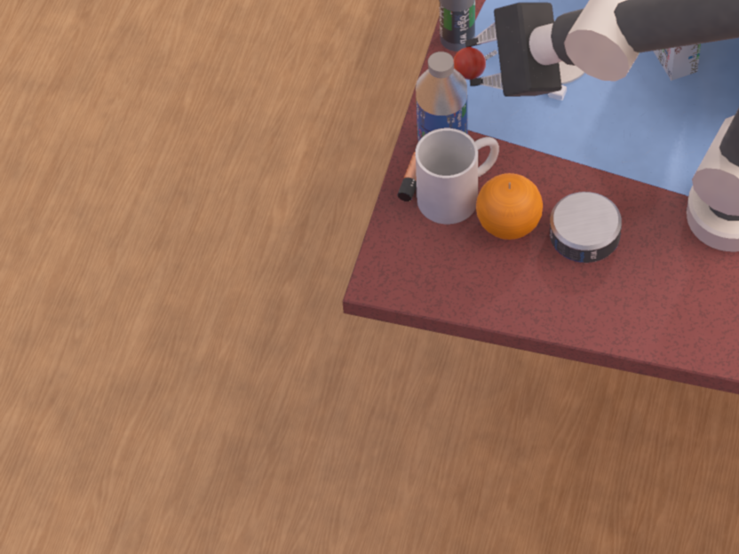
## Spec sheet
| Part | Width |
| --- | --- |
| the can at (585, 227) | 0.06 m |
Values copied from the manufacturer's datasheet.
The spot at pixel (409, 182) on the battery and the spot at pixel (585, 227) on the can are 0.16 m apart.
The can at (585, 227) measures 0.06 m across.
